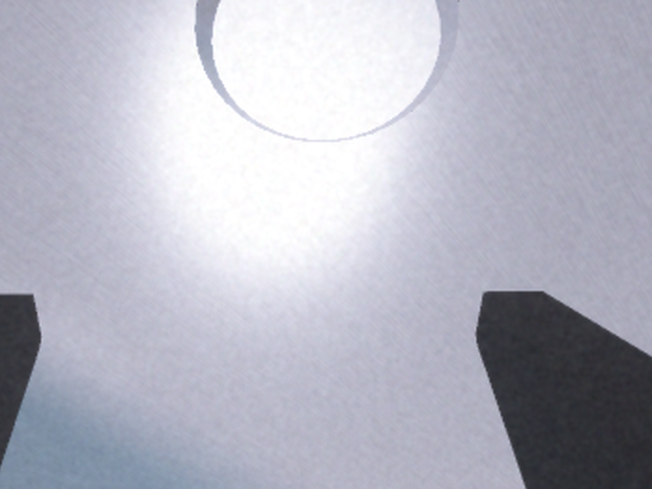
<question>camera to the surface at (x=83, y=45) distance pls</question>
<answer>28.6 cm</answer>
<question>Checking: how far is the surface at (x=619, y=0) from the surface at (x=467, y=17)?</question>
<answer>5.6 cm</answer>
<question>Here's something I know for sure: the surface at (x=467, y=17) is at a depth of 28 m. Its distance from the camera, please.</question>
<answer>That 28 m doesn't fit this picture. I'd estimate 28.3 cm.</answer>
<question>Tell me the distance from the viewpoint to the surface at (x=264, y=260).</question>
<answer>38.2 cm</answer>
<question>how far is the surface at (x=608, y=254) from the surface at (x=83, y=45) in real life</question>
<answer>28.1 cm</answer>
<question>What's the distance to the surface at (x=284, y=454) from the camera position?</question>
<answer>54.4 cm</answer>
